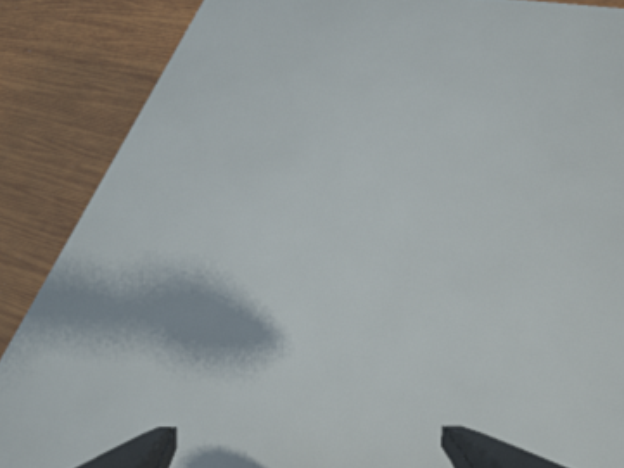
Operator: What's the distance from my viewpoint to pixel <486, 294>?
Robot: approx. 0.255 meters
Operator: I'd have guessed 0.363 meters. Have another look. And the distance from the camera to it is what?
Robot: approx. 0.255 meters
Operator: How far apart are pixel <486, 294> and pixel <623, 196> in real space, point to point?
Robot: approx. 0.083 meters
